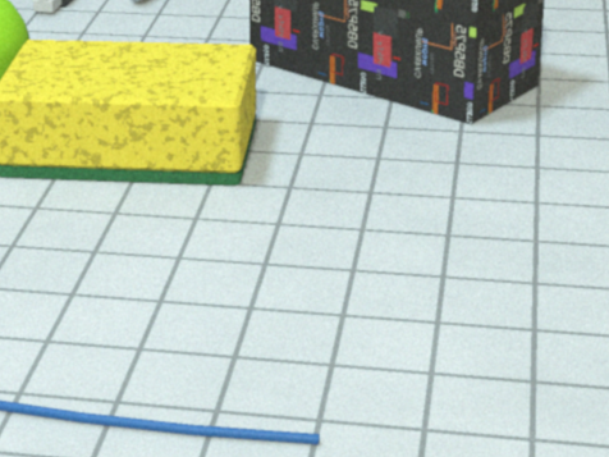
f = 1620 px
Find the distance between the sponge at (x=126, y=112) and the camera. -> 69.7 cm
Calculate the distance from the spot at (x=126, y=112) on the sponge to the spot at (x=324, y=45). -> 14.6 cm
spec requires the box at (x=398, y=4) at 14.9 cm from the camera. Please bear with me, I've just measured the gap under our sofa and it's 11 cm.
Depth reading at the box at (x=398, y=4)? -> 76.9 cm
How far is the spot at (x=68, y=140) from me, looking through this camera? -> 70.5 cm
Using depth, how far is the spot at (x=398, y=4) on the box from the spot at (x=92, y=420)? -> 30.5 cm
